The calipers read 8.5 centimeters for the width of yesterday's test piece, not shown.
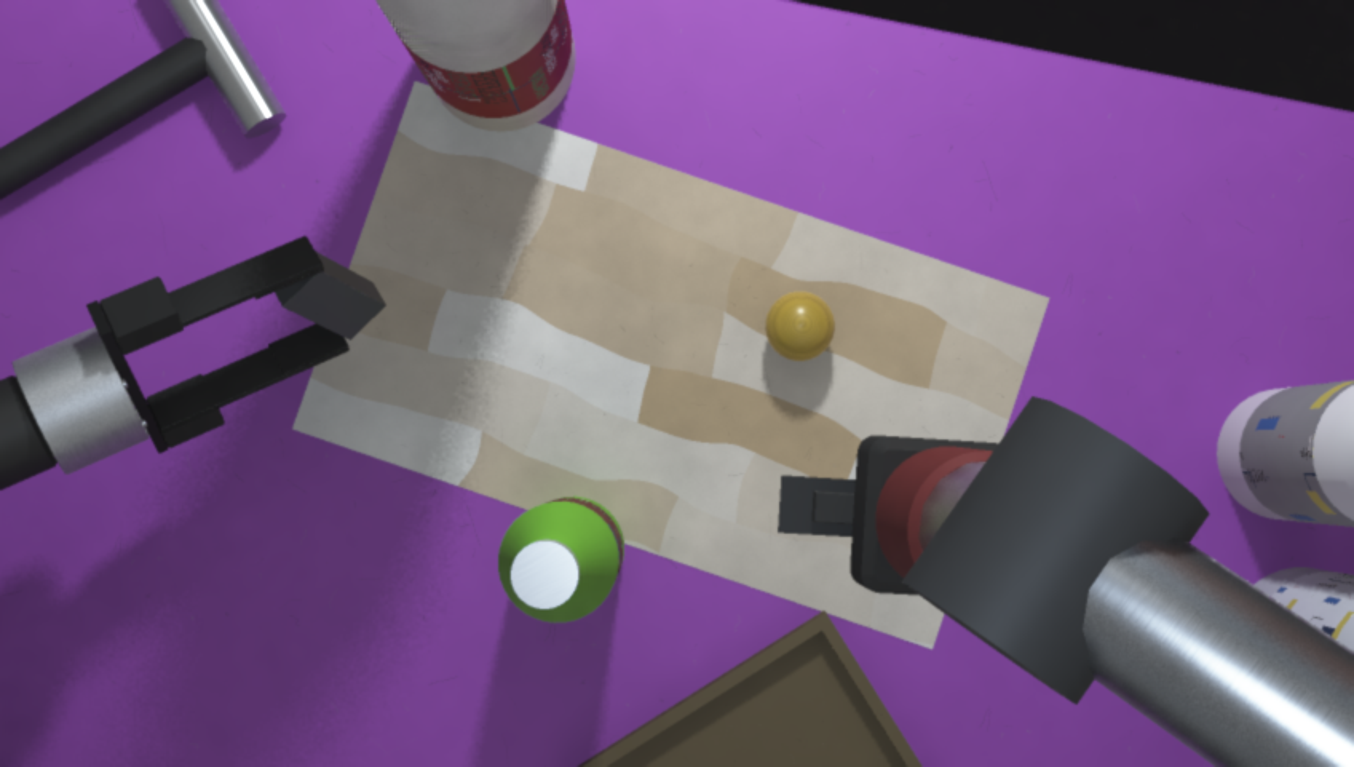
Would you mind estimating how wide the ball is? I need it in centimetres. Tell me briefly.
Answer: It's about 3.9 centimeters across.
